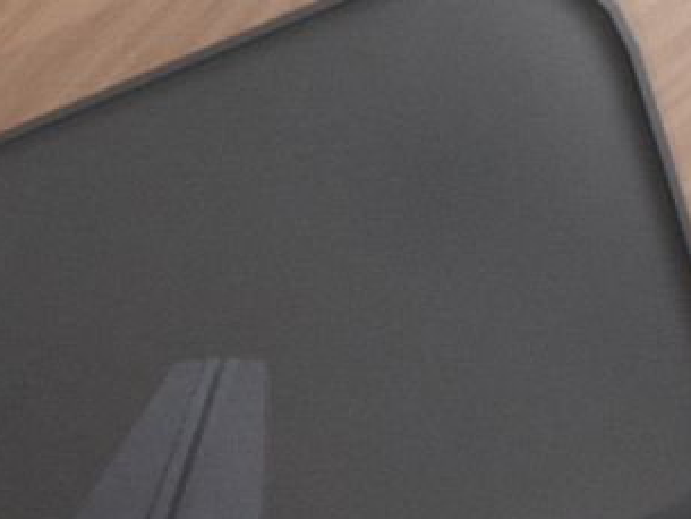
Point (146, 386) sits 27.2 centimetres from the camera.
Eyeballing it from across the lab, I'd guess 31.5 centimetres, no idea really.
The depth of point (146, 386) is 27.2 centimetres.
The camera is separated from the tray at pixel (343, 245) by 24.8 centimetres.
